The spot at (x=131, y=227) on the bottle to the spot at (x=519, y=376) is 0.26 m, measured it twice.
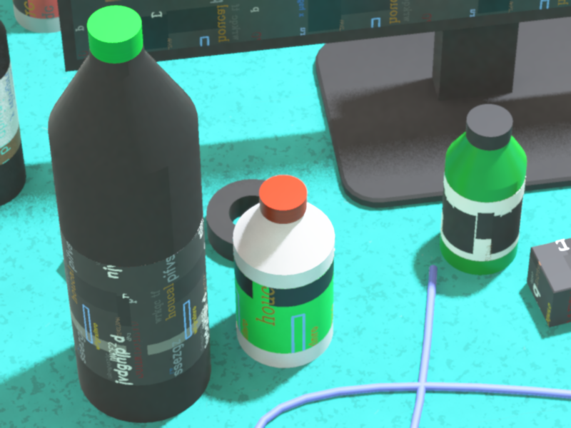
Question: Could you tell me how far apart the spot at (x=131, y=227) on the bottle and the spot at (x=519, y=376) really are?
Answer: 0.26 m

